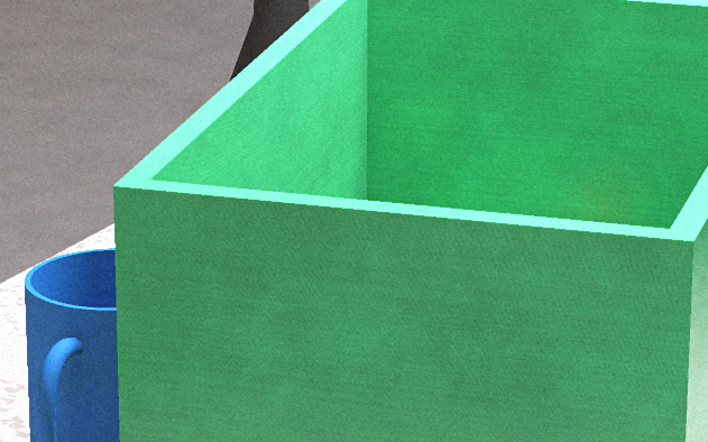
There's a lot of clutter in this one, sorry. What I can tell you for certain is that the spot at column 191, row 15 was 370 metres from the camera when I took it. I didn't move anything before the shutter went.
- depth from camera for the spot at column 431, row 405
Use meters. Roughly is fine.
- 1.4 metres
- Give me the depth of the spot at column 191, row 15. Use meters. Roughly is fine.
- It looks closer to 5 metres, so I'd double-check that 370 metres.
